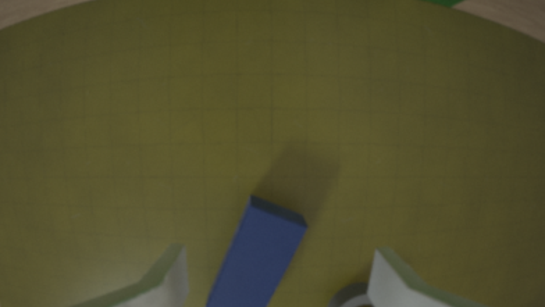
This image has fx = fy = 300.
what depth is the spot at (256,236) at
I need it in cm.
That's 18.3 cm.
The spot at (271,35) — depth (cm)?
About 19.6 cm.
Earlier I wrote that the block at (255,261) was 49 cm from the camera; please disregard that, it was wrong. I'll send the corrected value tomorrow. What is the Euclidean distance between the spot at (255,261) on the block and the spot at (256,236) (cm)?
Straight line: 1.8 cm.
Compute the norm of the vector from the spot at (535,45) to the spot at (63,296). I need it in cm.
My estimate is 53.5 cm.
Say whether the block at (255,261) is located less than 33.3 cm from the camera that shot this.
Yes
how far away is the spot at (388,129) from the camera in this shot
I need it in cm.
The depth is 20.7 cm.
